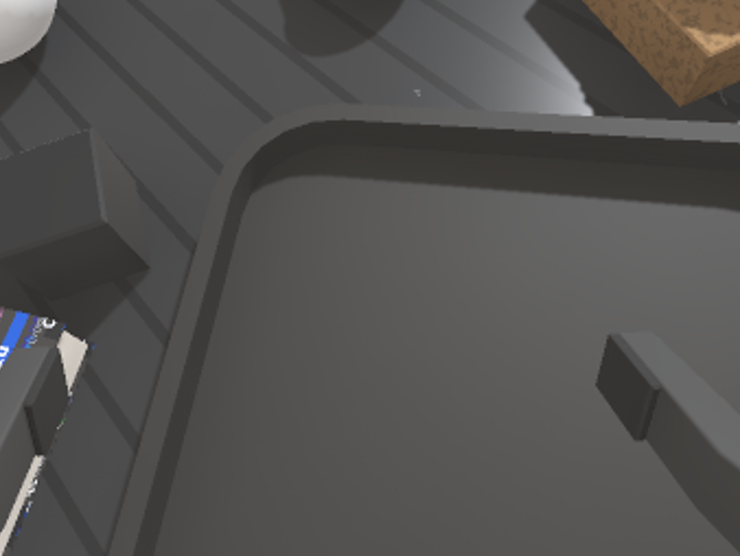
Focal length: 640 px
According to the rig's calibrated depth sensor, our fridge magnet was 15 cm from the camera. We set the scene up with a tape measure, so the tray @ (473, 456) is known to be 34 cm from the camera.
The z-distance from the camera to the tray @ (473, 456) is 34 cm.
